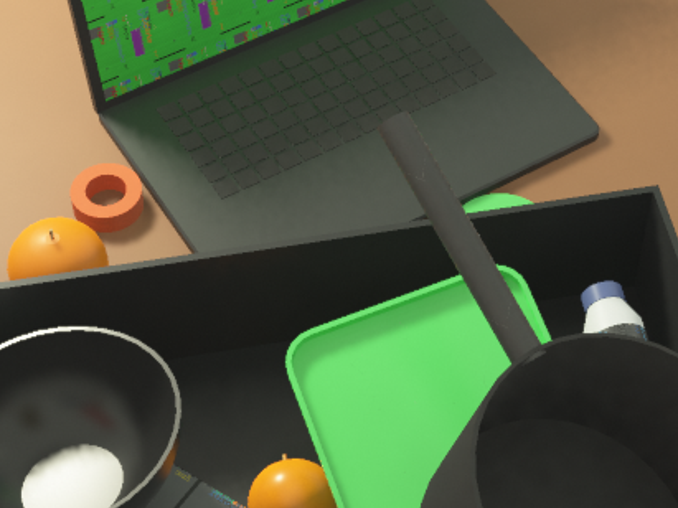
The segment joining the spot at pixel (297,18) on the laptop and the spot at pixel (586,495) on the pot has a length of 562 mm.
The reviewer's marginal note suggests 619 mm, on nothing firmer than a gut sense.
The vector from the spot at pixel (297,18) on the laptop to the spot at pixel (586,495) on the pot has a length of 562 mm.
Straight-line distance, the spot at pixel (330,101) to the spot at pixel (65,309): 328 mm.
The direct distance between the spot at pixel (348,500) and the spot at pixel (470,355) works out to 130 mm.
